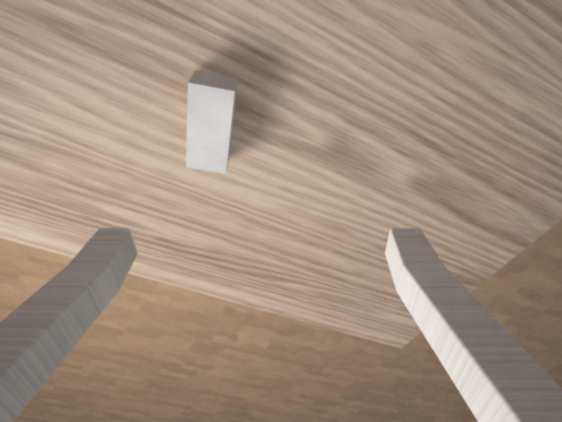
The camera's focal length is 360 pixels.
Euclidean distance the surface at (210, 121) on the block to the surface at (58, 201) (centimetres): 21.5
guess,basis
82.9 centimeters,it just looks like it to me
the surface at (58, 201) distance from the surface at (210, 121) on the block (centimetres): 21.5
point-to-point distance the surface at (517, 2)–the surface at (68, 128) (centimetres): 40
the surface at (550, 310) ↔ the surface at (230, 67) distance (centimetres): 229
